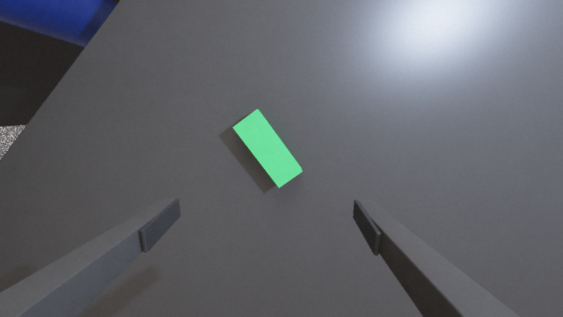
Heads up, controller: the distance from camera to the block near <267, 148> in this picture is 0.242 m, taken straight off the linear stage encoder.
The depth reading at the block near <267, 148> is 0.242 m.
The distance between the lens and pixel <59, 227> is 0.272 m.
